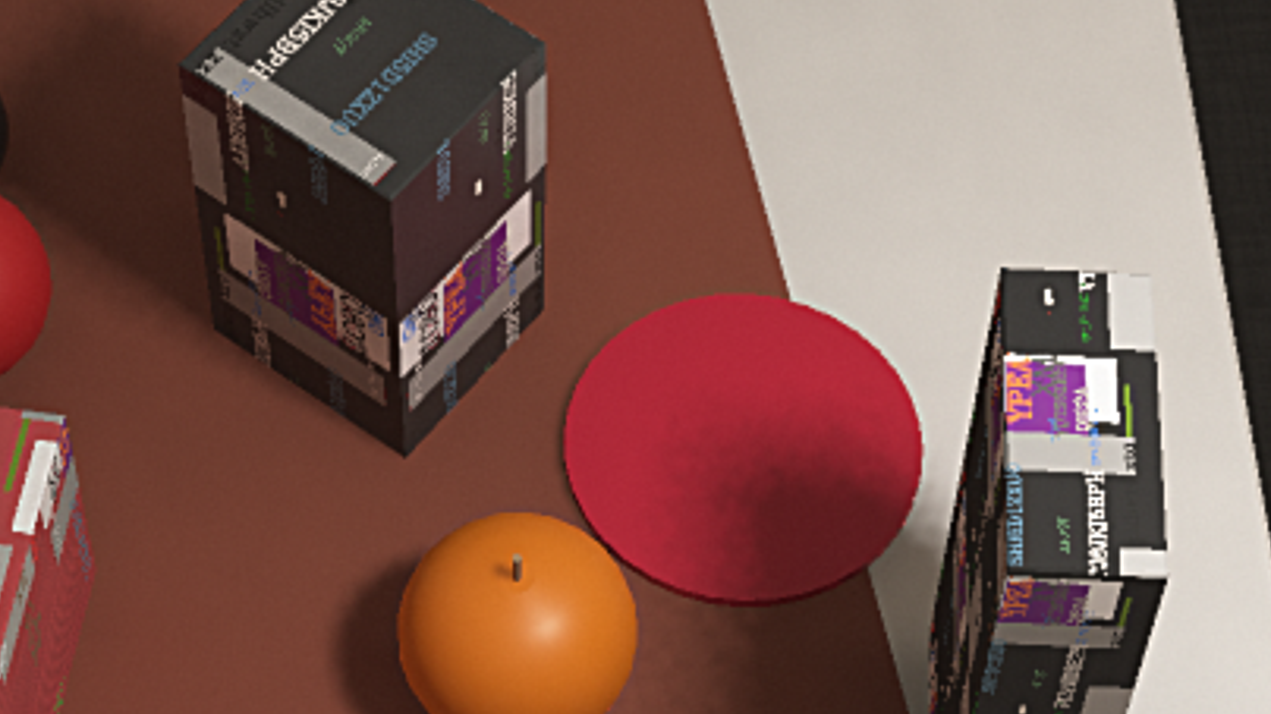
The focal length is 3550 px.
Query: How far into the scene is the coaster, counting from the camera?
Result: 101.1 cm
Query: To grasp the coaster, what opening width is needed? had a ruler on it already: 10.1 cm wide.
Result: 10.1 cm
